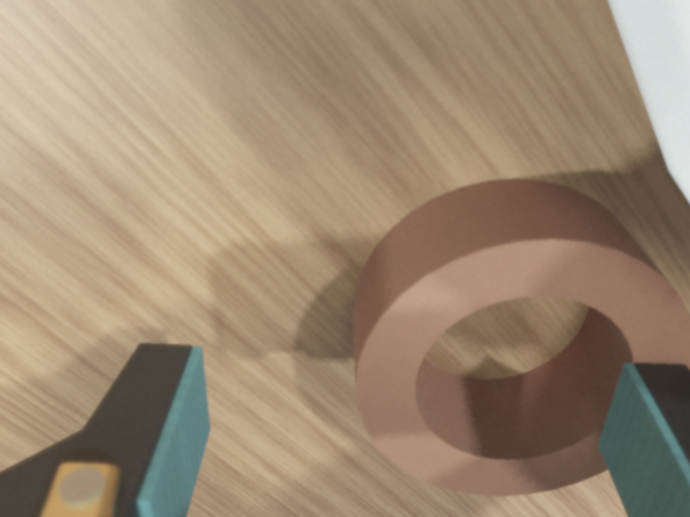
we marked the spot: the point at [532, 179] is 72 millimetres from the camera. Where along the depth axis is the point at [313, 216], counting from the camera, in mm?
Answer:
74
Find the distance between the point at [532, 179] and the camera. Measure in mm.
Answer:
72
